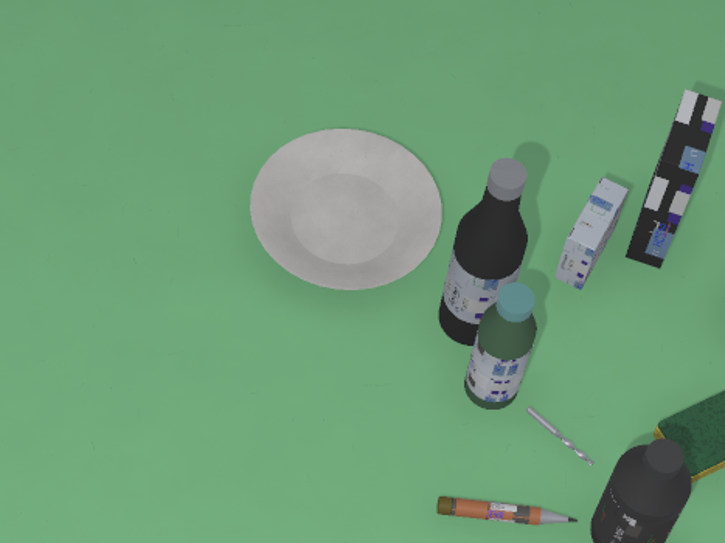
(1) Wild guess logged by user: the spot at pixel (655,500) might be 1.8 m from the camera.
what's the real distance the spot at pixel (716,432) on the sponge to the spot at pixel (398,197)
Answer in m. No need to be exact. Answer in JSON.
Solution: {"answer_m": 0.4}
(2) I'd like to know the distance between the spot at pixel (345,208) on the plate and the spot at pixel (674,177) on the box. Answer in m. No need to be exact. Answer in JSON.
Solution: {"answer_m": 0.3}
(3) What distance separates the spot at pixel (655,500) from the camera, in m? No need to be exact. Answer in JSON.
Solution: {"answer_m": 1.5}
